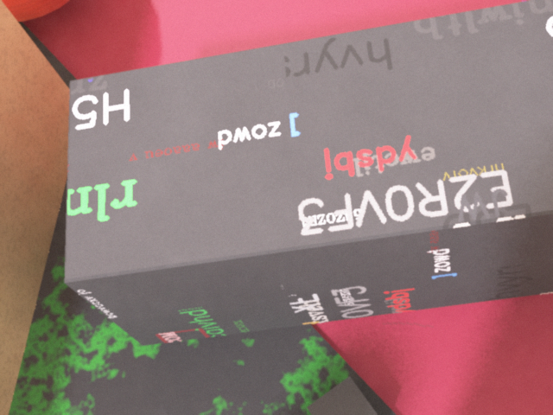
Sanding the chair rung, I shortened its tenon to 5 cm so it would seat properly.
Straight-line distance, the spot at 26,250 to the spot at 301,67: 13.2 cm.
